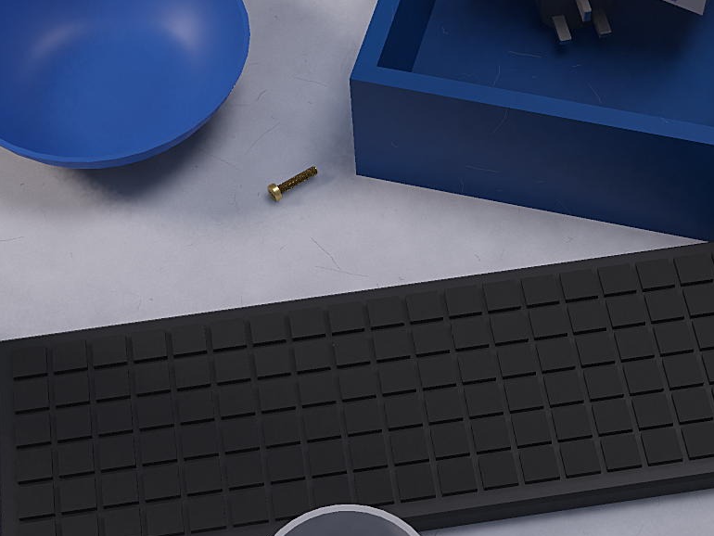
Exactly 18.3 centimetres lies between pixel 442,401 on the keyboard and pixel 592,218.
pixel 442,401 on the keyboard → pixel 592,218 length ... 18.3 centimetres
